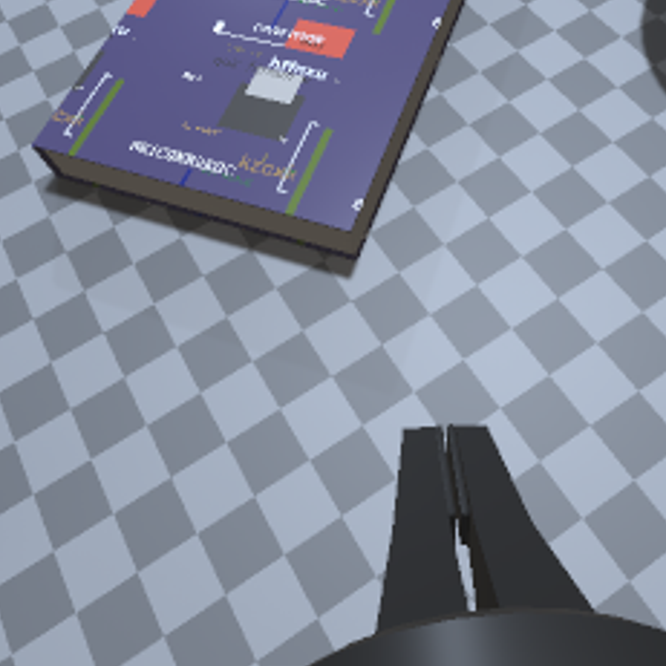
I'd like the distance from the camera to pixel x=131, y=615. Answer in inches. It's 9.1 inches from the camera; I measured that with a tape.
9.1
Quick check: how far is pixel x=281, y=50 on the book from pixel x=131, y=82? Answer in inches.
2.5
